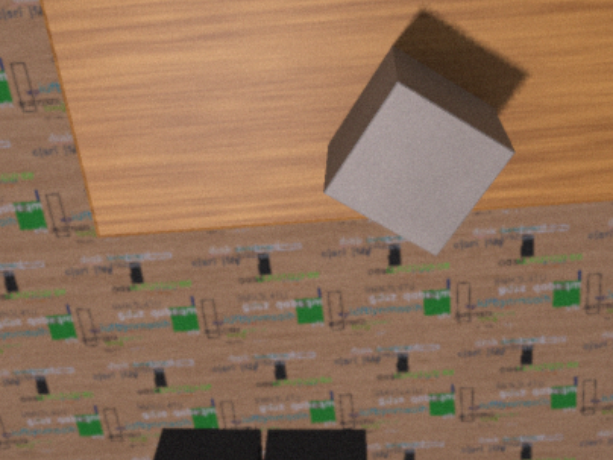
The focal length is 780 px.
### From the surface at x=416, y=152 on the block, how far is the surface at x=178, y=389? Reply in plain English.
They're about 131.7 cm apart.

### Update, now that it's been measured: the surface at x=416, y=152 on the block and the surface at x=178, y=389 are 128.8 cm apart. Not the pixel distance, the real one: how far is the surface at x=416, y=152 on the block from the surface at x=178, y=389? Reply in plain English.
Based on your figure, 128.8 cm.

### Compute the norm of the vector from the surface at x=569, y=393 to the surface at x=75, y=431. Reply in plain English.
It comes to 90.7 cm.

